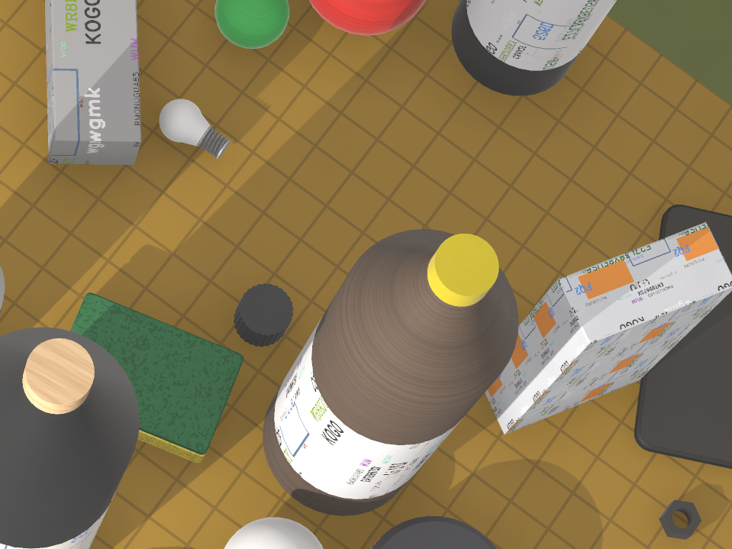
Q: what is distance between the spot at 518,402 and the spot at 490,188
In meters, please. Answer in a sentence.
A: In the real scene, the spot at 518,402 and the spot at 490,188 are separated by 0.15 m, point to point.
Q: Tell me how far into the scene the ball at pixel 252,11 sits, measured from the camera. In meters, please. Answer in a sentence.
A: The depth of the ball at pixel 252,11 is 1.59 m.
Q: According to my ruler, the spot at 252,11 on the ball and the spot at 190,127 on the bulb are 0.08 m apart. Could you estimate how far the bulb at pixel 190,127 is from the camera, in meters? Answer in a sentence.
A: In camera coordinates, the bulb at pixel 190,127 has a depth of 1.68 m.
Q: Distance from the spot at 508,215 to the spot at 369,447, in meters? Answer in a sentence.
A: Between the spot at 369,447 and the spot at 508,215, the distance is 0.27 m.
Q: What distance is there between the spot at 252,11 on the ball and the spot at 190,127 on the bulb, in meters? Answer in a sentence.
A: The segment joining the spot at 252,11 on the ball and the spot at 190,127 on the bulb has a length of 0.08 m.
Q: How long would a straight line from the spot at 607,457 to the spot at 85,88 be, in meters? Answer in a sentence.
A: Going straight from the spot at 607,457 to the spot at 85,88 covers 0.38 m.
